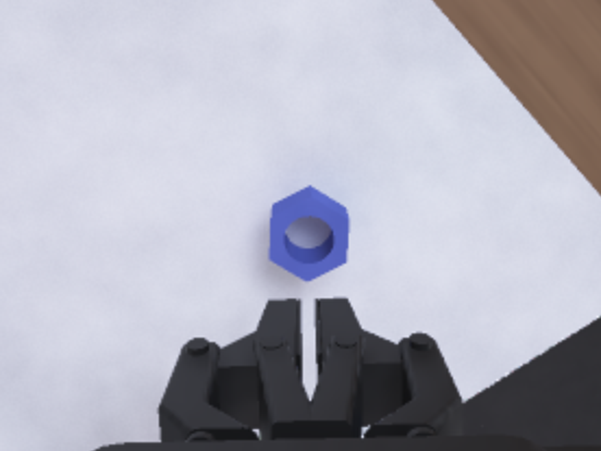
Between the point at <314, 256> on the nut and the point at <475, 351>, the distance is 7 centimetres.
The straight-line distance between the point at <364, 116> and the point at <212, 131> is 5 centimetres.
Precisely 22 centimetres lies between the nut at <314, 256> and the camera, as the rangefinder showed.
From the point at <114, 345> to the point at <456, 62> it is 17 centimetres.
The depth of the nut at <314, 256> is 22 centimetres.
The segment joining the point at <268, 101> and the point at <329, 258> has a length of 6 centimetres.
